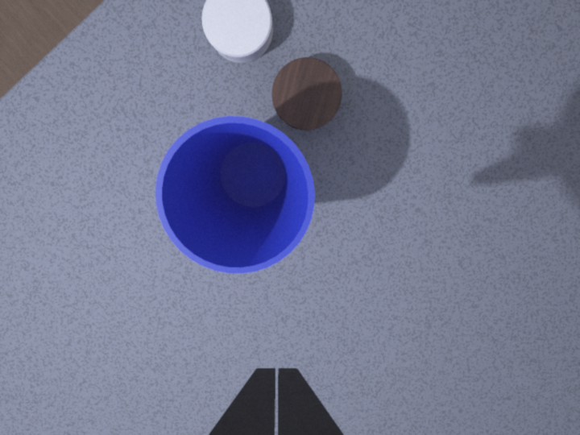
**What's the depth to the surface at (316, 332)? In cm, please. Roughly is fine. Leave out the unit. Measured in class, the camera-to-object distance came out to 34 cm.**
34

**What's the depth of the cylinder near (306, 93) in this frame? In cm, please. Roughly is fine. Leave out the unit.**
28

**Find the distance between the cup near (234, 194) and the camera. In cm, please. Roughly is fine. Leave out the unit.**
31

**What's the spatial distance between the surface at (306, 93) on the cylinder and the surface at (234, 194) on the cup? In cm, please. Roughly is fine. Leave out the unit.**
9

